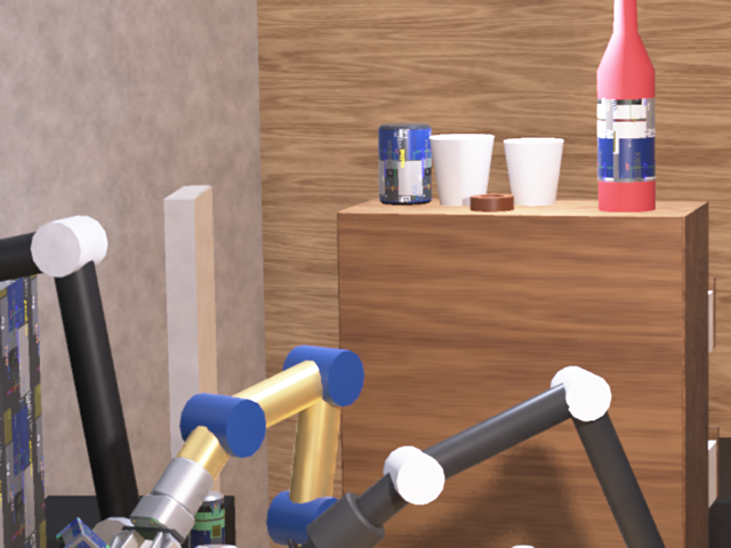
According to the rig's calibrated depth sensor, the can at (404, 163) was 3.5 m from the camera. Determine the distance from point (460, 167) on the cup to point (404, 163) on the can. About 0.08 m
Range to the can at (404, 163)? 3.5 m
